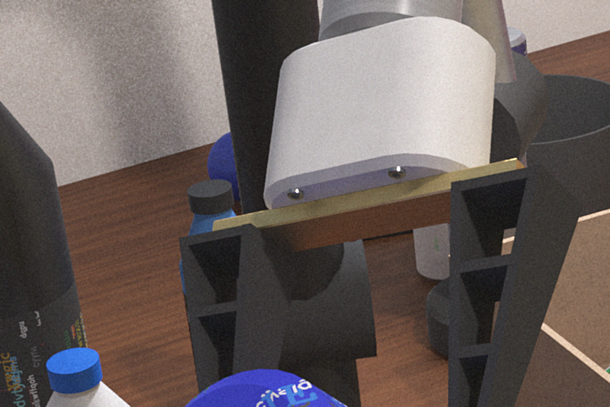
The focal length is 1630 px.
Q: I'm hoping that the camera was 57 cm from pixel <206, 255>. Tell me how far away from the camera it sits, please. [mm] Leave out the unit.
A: 492
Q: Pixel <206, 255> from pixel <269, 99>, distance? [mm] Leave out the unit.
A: 303
